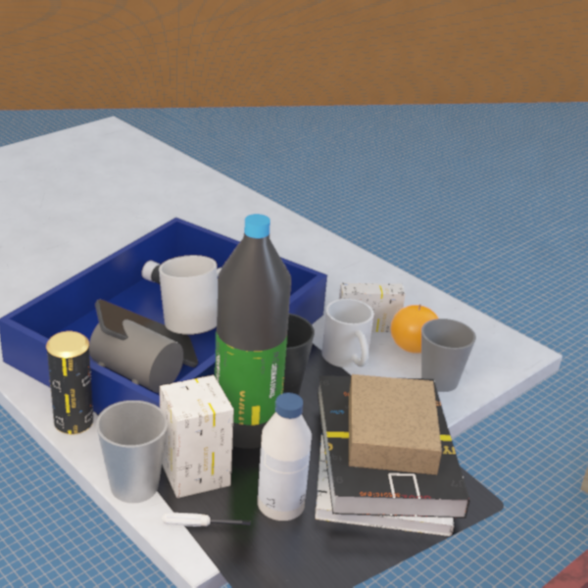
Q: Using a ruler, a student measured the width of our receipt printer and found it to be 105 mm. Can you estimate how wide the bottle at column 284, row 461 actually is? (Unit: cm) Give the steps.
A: Depth ≈ 107.0 cm
Edge pixels: (260, 454), (308, 458)
Apparent size = √((308 − 260)² + (458 − 454)²) = 48 px
Focal length ≈ 940 px
Actual size = depth × apparent size / focal length = 107.0 × 48 / 940 = 5.5 cm
